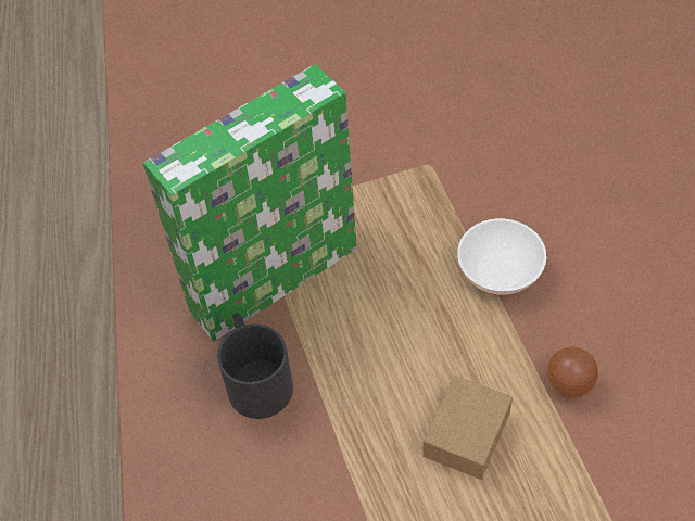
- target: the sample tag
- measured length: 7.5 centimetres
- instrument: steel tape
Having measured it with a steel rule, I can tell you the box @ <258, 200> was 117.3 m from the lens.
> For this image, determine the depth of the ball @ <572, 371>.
120.1 centimetres.
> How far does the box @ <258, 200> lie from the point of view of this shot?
117.3 m can't be right. It looks like about 117.3 centimetres.
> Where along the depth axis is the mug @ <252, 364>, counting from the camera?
128.3 centimetres.
